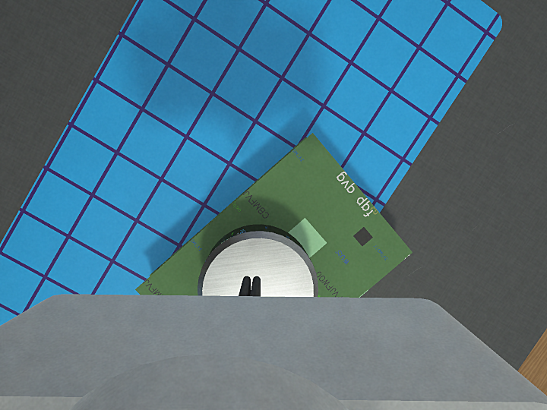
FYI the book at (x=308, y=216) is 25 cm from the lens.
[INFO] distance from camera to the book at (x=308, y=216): 25 cm
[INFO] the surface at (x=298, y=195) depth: 24.8 cm
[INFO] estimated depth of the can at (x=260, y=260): 21.6 cm
